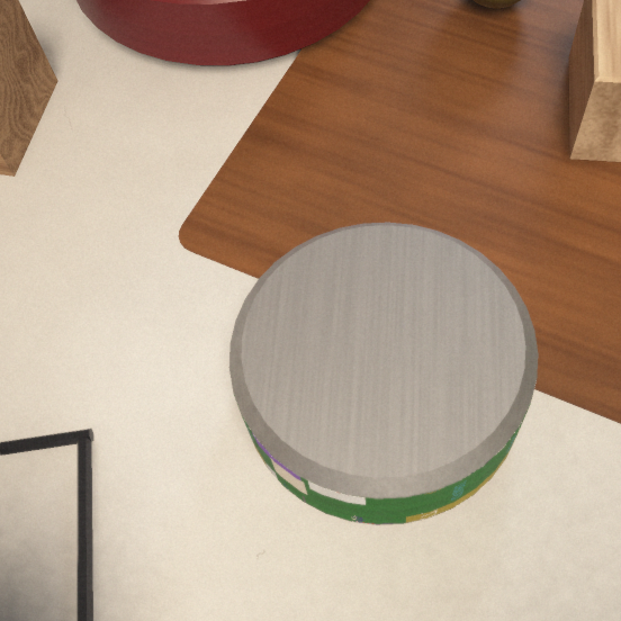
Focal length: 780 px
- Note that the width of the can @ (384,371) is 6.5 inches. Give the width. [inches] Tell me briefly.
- 6.5 inches
